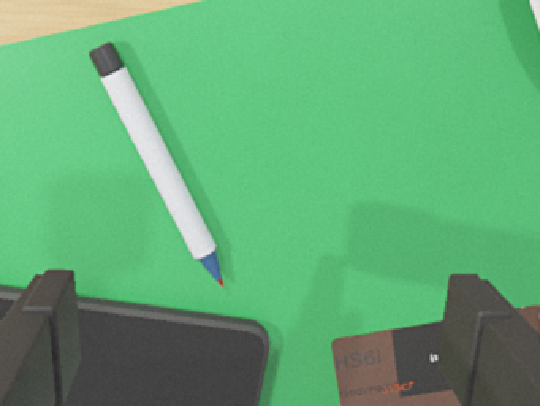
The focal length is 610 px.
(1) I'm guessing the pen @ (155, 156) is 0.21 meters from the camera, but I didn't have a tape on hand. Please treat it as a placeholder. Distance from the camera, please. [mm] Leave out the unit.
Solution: 212
